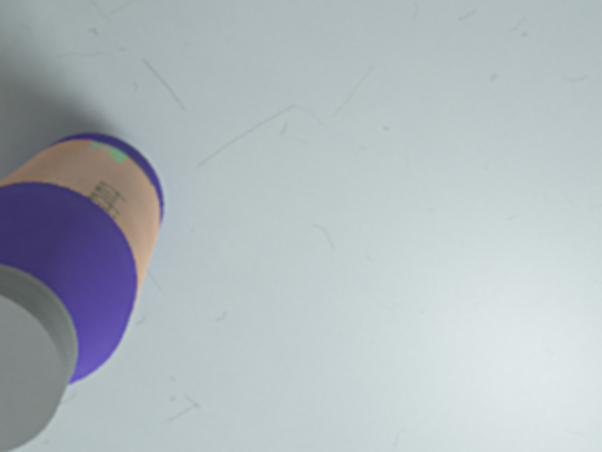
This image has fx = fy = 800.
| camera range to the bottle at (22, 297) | 126 millimetres |
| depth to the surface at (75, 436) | 265 millimetres |
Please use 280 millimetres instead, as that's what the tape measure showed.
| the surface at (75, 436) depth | 280 millimetres |
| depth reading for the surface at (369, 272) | 274 millimetres |
